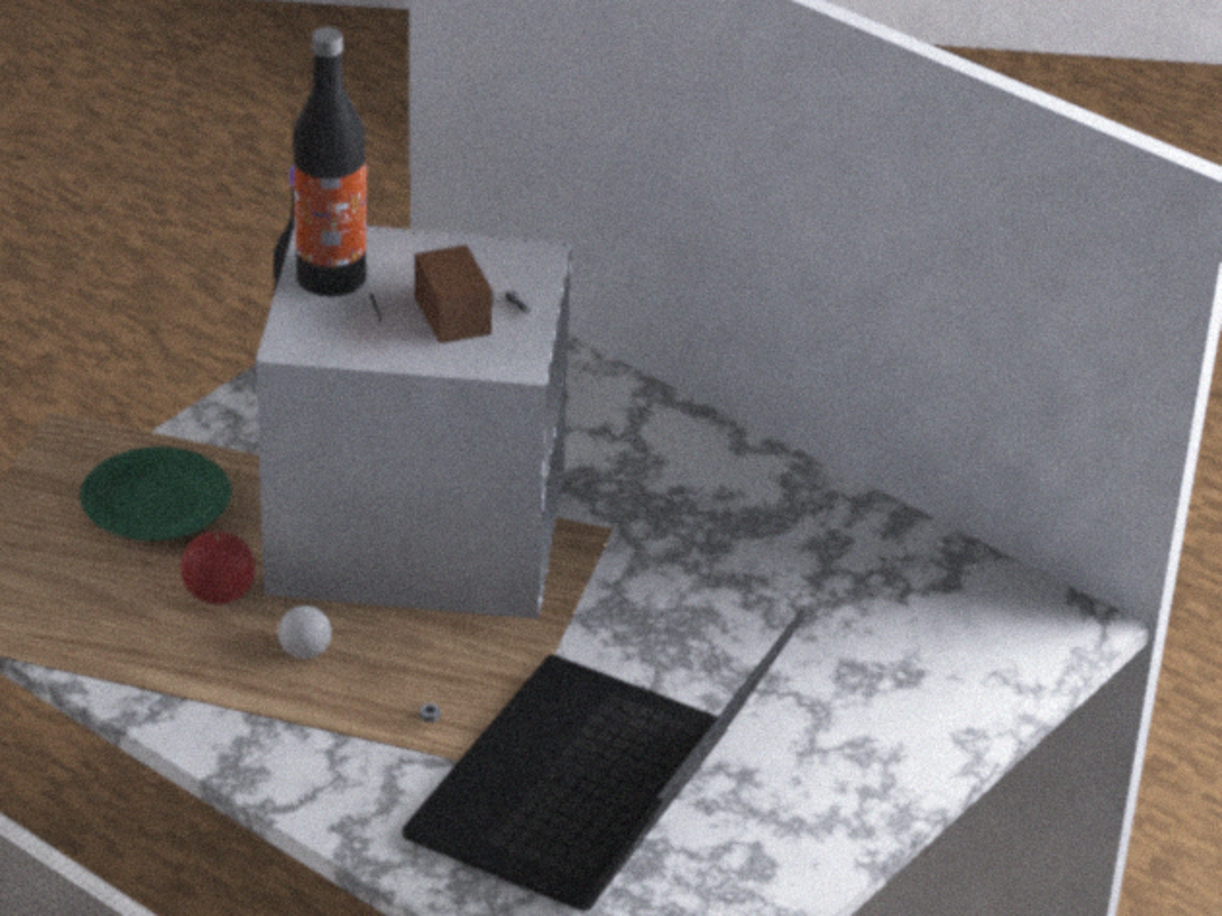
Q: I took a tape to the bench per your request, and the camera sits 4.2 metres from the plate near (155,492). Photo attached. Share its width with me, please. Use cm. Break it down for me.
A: Distance ≈ 420.0 cm (from the question)
Opposite edges: (80, 492), (229, 492)
Apparent size = 229 - 80 = 149 px
Focal length ≈ 3530 px
Actual size = distance * apparent size / focal length = 420.0 * 149 / 3530 = 17.7 cm
